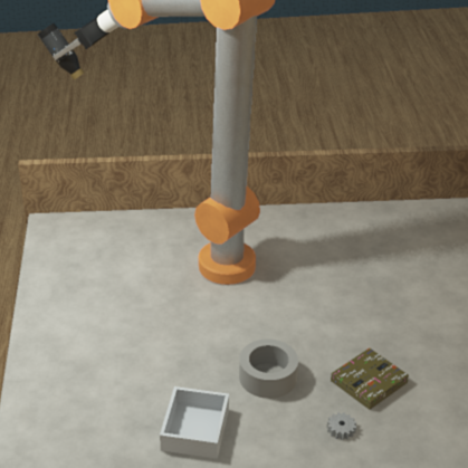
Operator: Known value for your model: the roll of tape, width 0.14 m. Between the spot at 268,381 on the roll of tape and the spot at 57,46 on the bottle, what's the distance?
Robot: Straight line: 1.16 m.
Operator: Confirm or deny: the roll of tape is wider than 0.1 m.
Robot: yes
